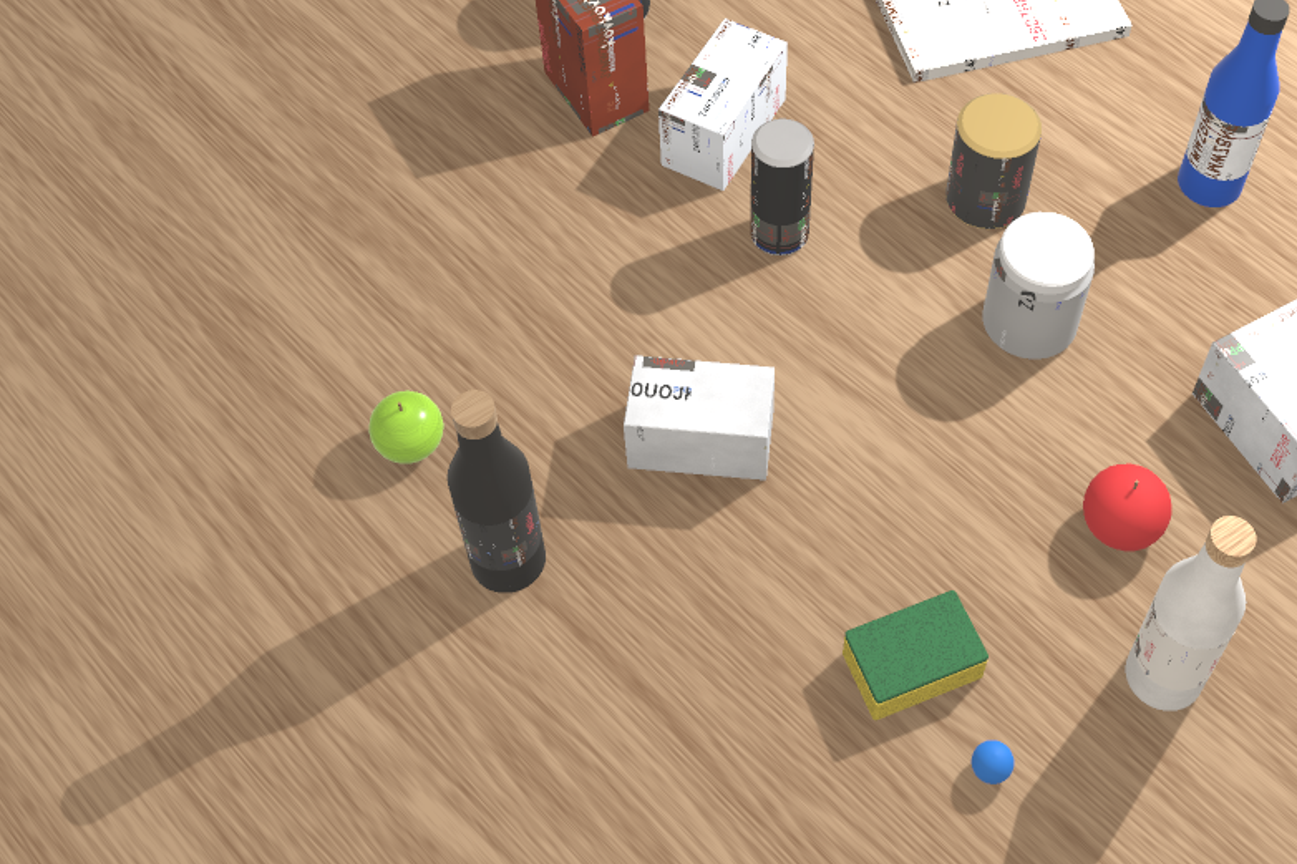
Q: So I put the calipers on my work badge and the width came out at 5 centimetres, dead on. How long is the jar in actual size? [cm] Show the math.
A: Distance from the camera: about 147.9 cm
Edge pixels: (1020, 355), (1055, 215)
Apparent size = sqrt((1055 - 1020)^2 + (355 - 215)^2) = 144 px
Focal length: about 1750 px
Real size = distance from the camera * apparent size / focal length = 147.9 * 144 / 1750 = 12.2 cm
